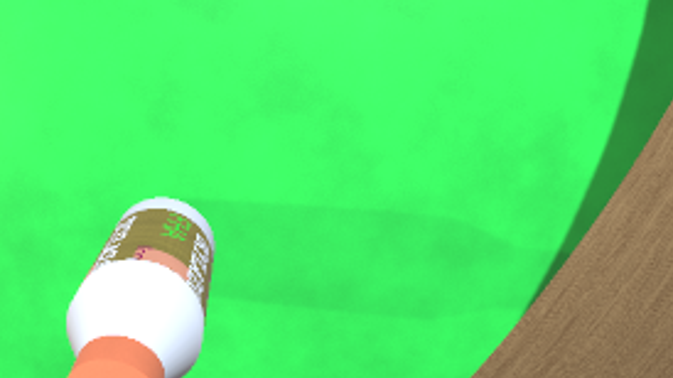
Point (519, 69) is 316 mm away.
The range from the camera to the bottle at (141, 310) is 201 mm.
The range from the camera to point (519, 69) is 316 mm.
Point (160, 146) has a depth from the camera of 297 mm.
